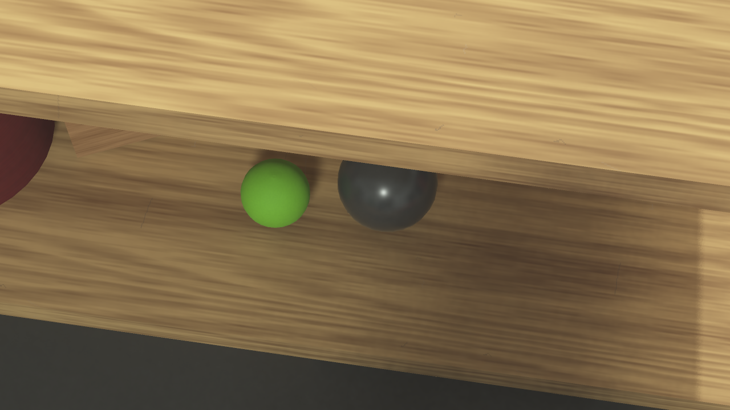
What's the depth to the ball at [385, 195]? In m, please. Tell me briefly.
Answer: Its depth is about 0.468 m.
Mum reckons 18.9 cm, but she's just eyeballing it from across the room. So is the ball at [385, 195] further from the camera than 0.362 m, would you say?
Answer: yes
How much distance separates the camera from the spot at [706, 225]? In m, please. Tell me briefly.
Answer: About 0.505 m from the camera.
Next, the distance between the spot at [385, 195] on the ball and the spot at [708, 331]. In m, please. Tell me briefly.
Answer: Straight line: 0.139 m.
